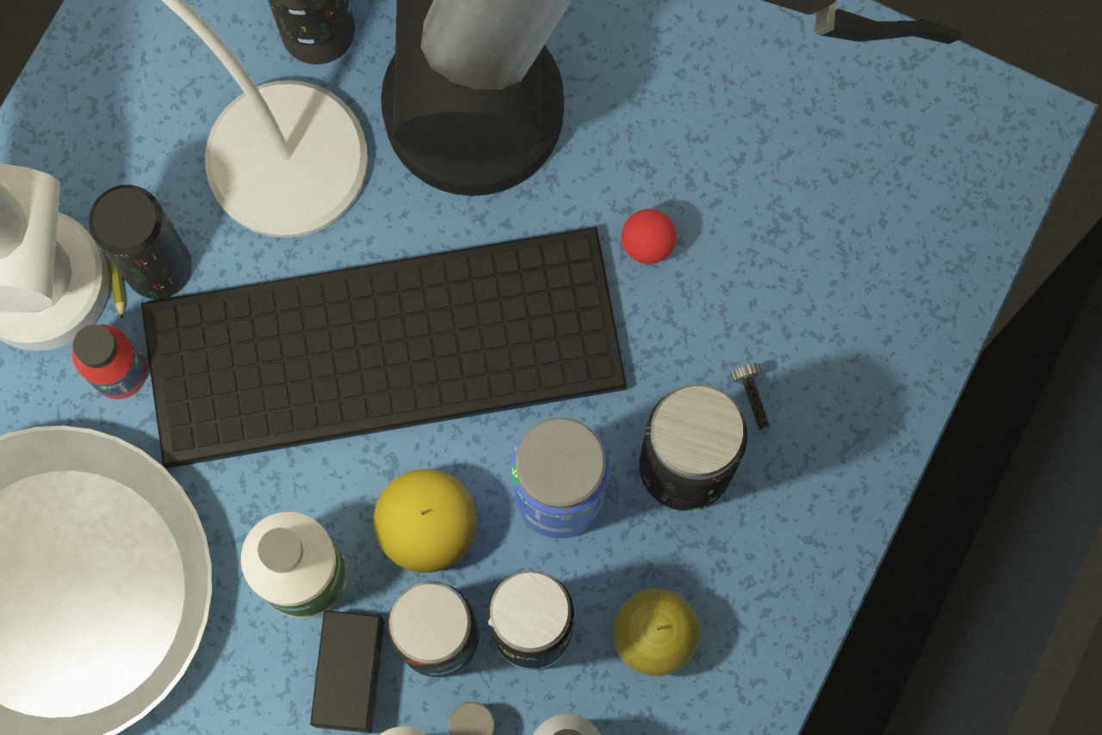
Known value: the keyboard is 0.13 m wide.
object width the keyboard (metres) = 0.13
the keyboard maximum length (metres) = 0.36
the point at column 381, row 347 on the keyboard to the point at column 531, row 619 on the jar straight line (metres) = 0.28
